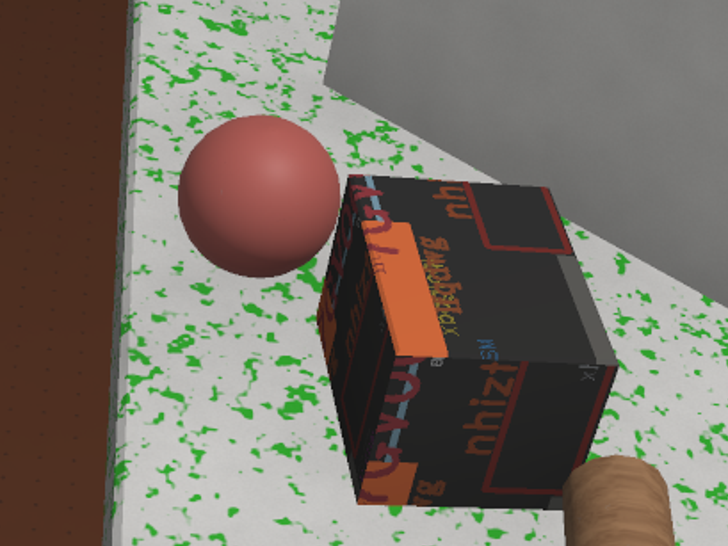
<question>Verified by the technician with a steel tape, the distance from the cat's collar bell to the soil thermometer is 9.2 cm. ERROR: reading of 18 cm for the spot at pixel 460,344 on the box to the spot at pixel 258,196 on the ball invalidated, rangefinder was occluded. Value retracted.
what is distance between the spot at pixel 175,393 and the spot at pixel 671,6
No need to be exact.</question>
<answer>17 cm.</answer>
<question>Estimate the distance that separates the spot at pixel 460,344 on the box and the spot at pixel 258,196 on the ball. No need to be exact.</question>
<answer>8 cm.</answer>
